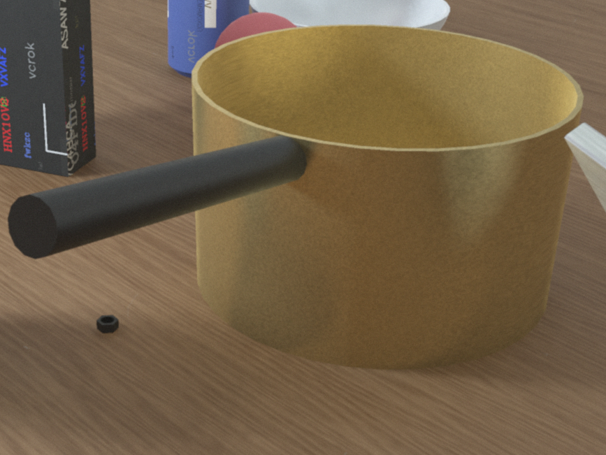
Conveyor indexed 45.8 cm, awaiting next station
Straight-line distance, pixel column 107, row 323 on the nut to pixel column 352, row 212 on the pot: 14.3 cm.
